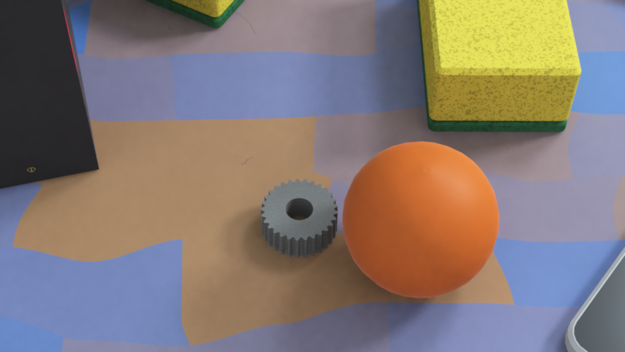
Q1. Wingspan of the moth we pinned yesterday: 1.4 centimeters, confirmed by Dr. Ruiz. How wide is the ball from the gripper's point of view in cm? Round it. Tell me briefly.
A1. Something like 6 centimeters.

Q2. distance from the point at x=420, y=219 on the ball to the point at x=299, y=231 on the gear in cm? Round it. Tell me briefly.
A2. About 6 centimeters.

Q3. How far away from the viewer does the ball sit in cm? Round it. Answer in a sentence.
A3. The depth is 37 centimeters.

